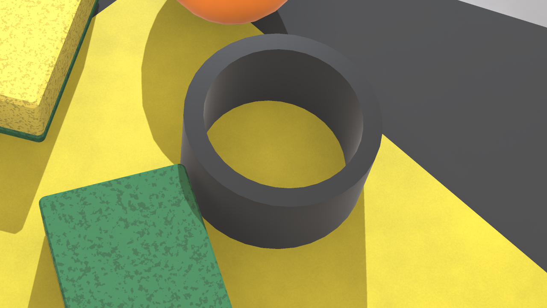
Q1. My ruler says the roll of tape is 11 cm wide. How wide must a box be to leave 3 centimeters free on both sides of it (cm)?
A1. 17

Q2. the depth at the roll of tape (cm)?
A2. 61.5

